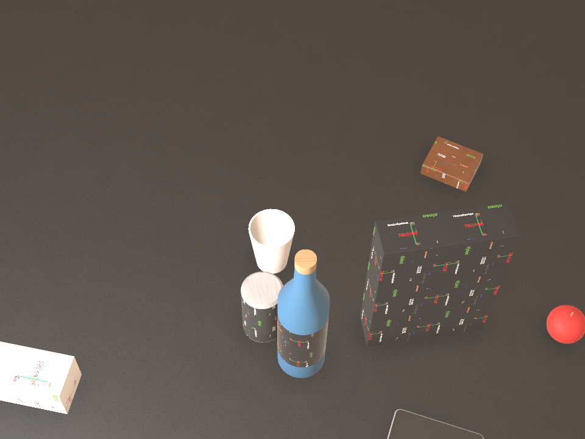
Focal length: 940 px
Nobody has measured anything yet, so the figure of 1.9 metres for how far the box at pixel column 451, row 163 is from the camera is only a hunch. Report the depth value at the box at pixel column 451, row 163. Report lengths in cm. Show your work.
Actual size ≈ 9.0 cm
Opposite edges: (428, 154), (474, 173)
Size in the image = √((474 − 428)² + (173 − 154)²) = 50 px
Depth = focal length × actual size ÷ size in the image = 940 × 9.0 ÷ 50 = 169.2 cm
